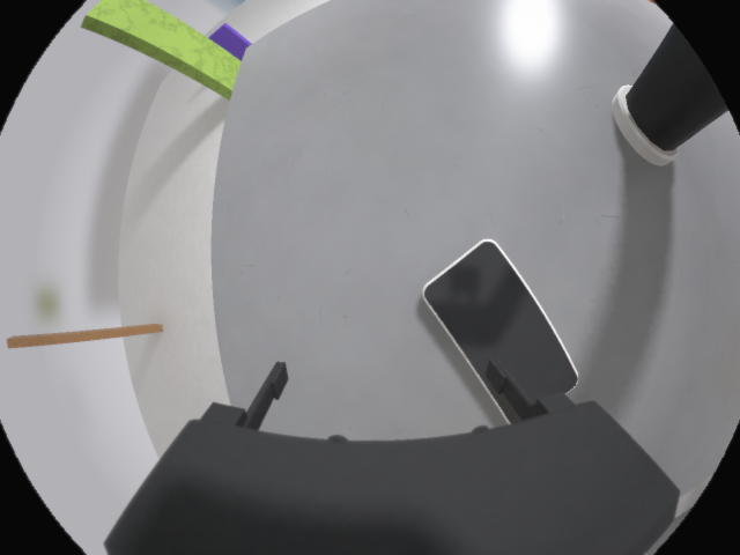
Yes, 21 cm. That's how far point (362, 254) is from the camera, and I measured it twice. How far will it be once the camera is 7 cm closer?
14 cm.
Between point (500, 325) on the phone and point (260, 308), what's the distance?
23.6 cm.
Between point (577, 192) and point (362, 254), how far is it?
19.5 cm.
